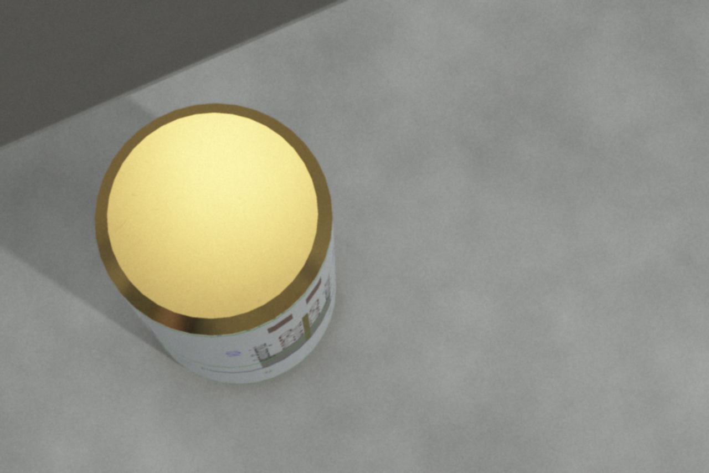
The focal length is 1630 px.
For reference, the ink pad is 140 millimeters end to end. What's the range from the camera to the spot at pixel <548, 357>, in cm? 56.4 centimetres
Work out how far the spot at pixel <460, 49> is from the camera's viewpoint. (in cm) 58.7 centimetres
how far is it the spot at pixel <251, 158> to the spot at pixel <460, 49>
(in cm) 15.7 centimetres
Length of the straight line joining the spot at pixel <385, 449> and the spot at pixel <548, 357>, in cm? 6.5 centimetres
